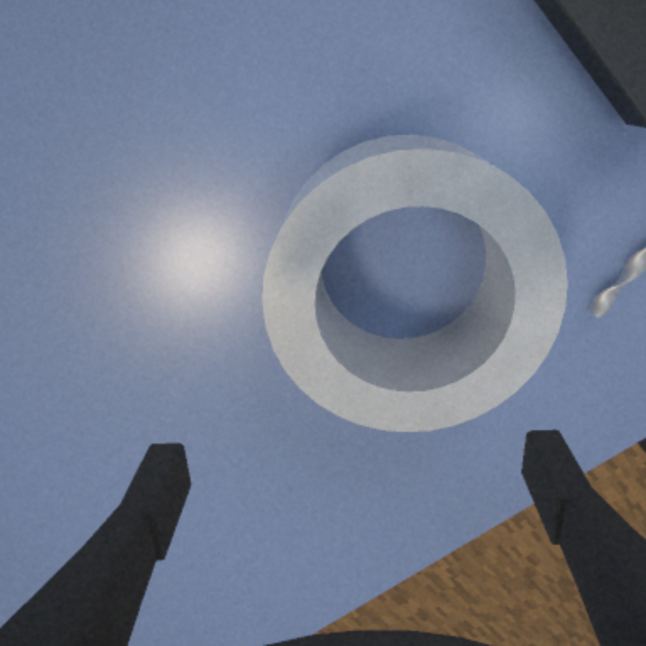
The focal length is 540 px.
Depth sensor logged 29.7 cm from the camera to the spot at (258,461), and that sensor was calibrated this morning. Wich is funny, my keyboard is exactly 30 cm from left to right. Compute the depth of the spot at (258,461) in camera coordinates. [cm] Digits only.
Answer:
29.7
